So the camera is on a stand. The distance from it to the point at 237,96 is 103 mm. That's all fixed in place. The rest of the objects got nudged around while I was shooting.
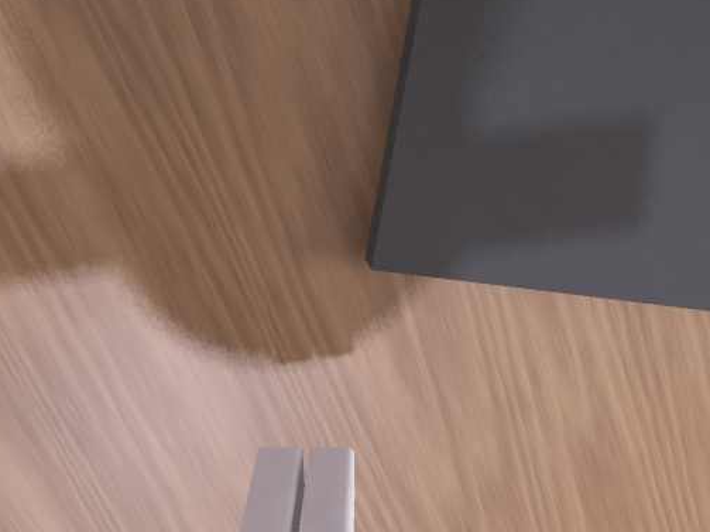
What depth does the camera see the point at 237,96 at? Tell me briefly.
The camera is 103 mm from the point at 237,96.
